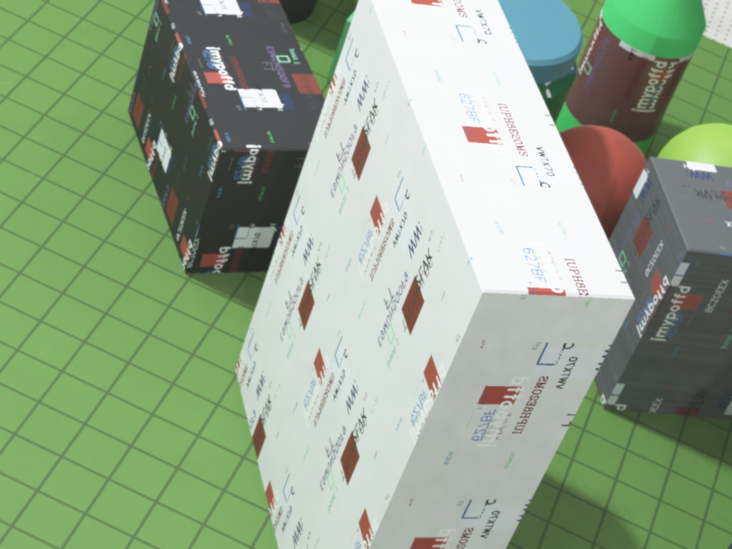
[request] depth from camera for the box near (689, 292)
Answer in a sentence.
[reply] The camera is separated from the box near (689, 292) by 0.855 m.
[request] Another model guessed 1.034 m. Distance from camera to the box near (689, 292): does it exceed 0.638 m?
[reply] yes
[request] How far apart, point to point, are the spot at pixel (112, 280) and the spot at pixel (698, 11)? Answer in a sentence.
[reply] The straight-line distance between the spot at pixel (112, 280) and the spot at pixel (698, 11) is 0.363 m.
